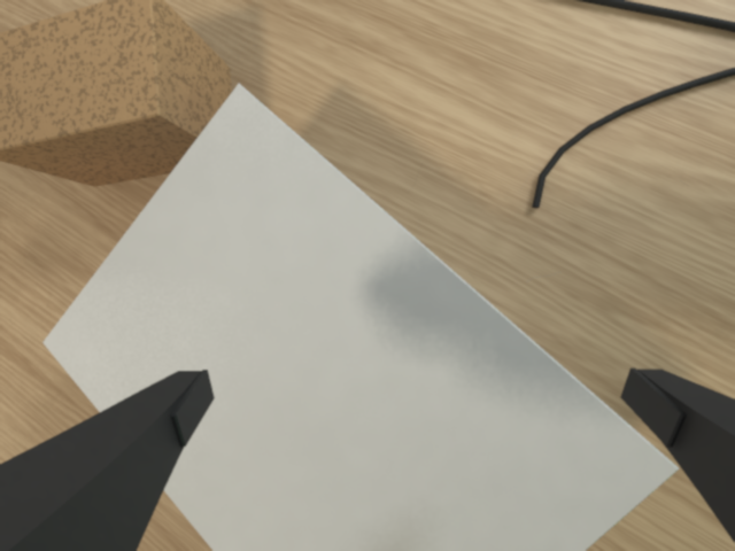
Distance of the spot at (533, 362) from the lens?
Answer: 0.13 m
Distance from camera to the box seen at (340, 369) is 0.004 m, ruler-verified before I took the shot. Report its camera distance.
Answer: About 0.14 m, going by the photo. Is 0.004 m a typo?
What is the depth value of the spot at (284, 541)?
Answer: 0.15 m
